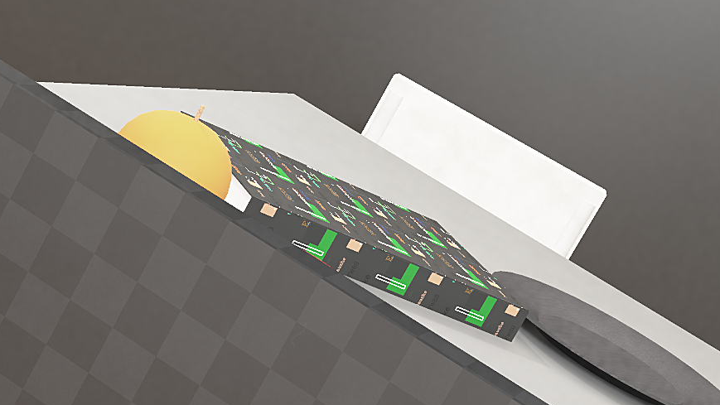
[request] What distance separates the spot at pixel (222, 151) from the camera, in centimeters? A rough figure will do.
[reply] 106
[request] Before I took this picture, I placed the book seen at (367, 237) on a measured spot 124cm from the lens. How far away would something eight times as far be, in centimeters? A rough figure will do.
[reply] 992
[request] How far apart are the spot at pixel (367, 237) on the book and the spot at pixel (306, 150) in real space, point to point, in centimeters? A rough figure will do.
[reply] 35
